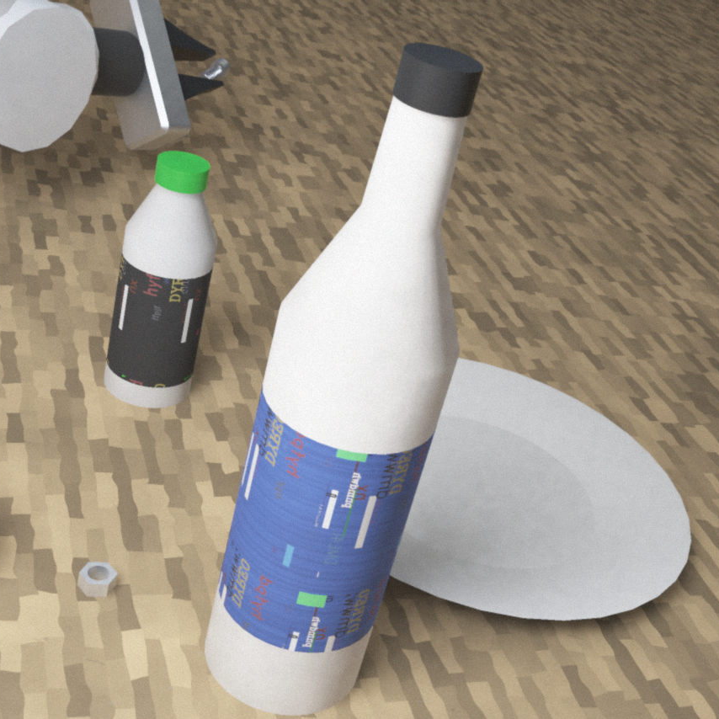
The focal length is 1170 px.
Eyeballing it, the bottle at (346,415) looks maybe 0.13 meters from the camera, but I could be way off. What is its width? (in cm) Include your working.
Depth ≈ 47.3 cm
Endpoints: (270, 352), (442, 406)
Span in the image = √((442 - 270)² + (406 - 352)²) = 180 px
Real span = depth × span in the image / focal length = 47.3 × 180 / 1170 = 7.3 cm
